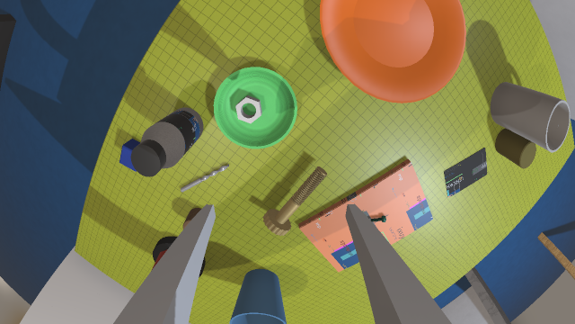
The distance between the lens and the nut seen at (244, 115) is 272 millimetres.
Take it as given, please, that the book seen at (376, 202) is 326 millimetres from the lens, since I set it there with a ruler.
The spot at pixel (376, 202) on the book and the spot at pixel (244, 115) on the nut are 206 millimetres apart.
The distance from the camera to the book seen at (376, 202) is 326 millimetres.
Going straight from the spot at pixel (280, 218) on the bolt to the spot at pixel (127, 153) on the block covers 212 millimetres.
